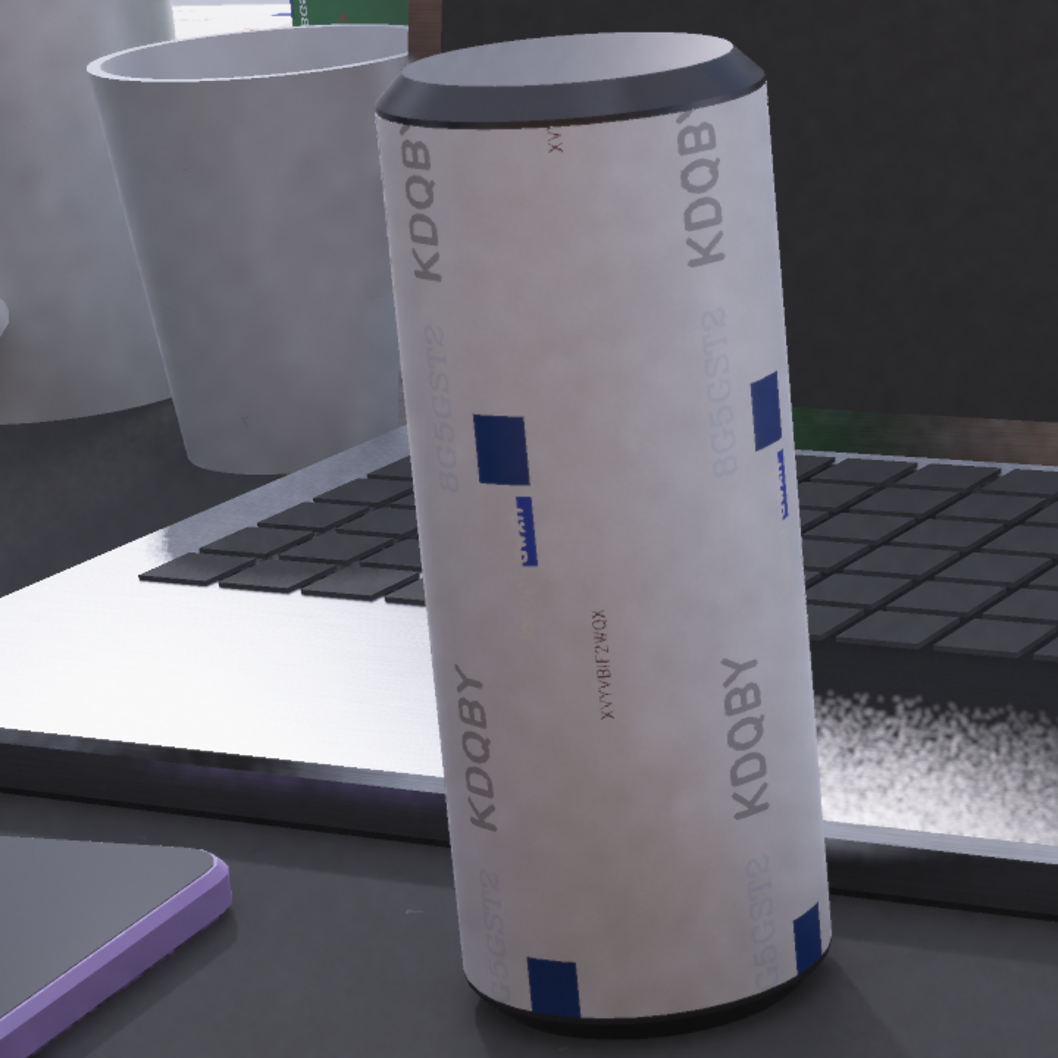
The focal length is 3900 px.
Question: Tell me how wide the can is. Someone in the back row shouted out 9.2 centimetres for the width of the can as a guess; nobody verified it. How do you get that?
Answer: Distance from the camera ≈ 53.6 cm
Edge pixels: (420, 551), (798, 522)
Span in the image = √((798 - 420)² + (551 - 522)²) = 379 px
True span = distance from the camera · span in the image / focal length = 53.6 · 379 / 3900 = 5.2 cm
